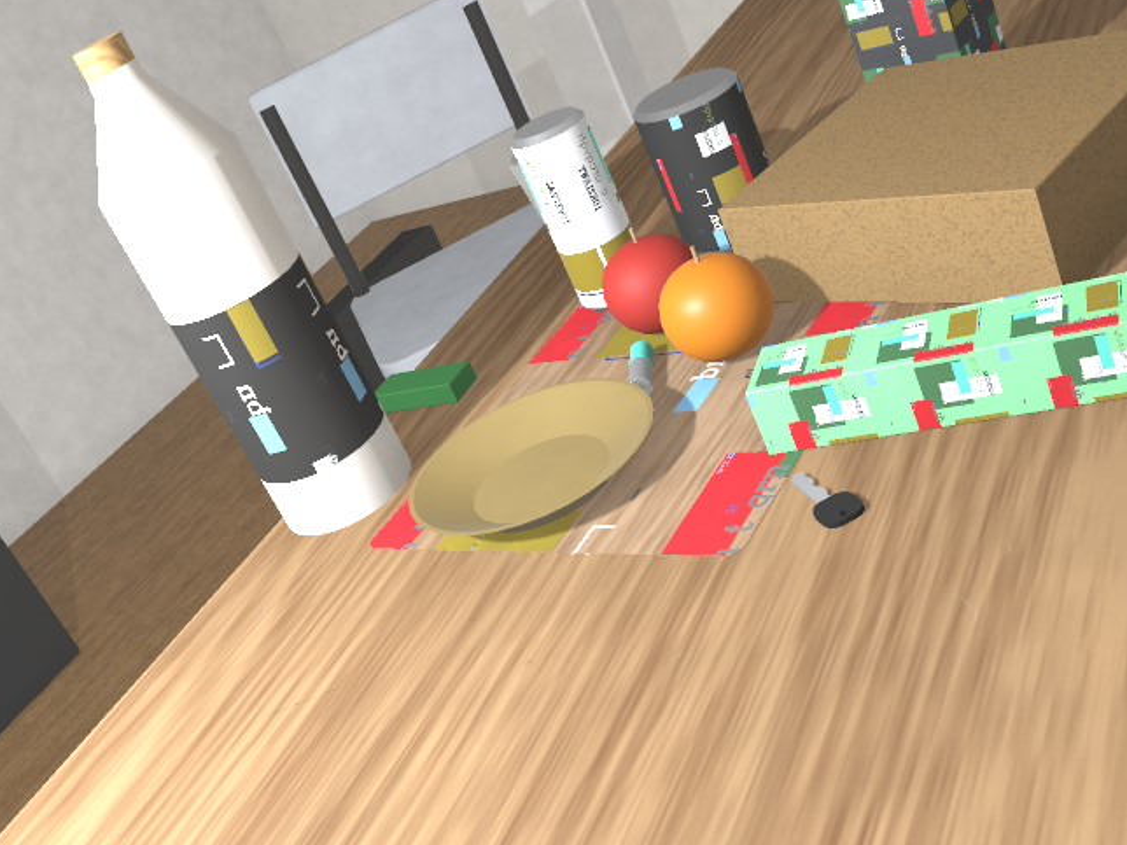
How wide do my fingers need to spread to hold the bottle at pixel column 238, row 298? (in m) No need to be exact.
0.08 m
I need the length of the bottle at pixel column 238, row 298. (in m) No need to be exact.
0.31 m
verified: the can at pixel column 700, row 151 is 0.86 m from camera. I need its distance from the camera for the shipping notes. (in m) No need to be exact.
0.86 m
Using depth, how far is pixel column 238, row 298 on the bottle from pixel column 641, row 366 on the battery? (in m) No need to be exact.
0.24 m
